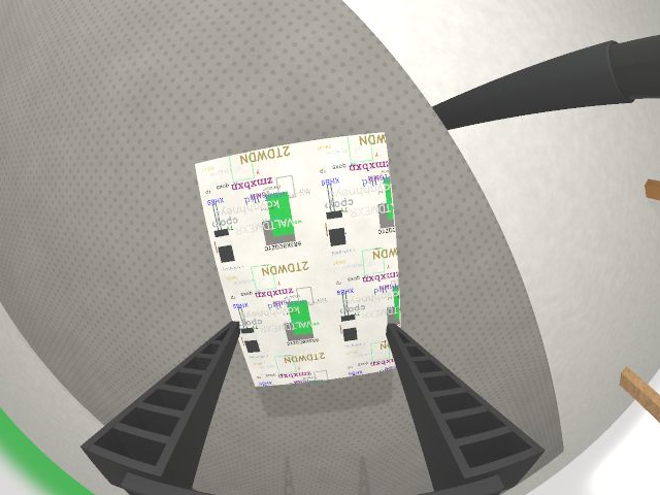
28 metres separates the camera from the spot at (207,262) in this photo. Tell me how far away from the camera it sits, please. 28 metres can't be right. It looks like about 0.246 metres.
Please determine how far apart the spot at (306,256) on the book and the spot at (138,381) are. approx. 0.289 metres
